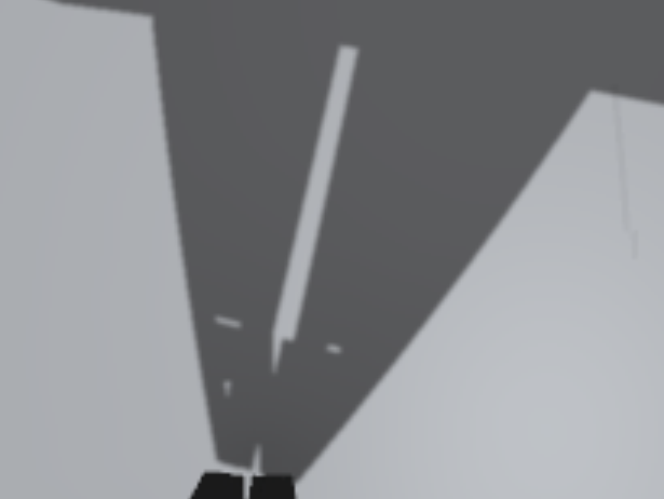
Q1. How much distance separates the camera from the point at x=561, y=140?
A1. 7.2cm from the camera.

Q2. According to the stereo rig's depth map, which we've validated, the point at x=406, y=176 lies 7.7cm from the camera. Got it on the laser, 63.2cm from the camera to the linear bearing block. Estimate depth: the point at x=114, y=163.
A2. 8.5cm.

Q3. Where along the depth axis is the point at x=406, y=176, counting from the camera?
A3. The depth is 7.7cm.

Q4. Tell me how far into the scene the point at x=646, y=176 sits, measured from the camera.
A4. It's 7.1cm away.

